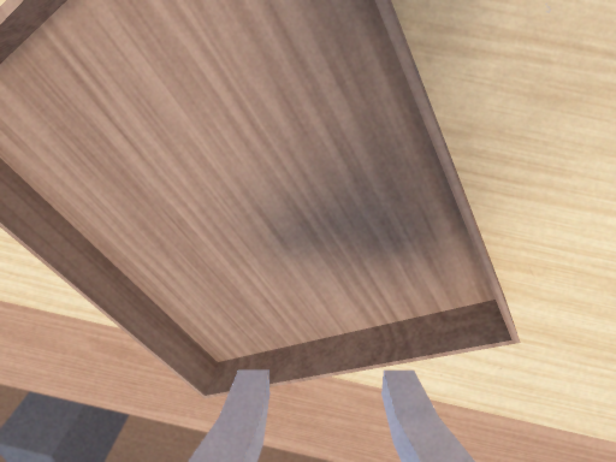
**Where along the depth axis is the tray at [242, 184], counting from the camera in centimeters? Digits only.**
17

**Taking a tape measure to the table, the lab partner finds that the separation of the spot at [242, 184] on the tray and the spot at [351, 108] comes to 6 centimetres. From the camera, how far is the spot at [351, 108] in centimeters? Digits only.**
14.3

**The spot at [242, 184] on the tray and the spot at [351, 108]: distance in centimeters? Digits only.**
6

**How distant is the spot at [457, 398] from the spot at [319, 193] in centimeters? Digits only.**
18.2

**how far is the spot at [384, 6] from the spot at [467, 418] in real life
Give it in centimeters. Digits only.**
27

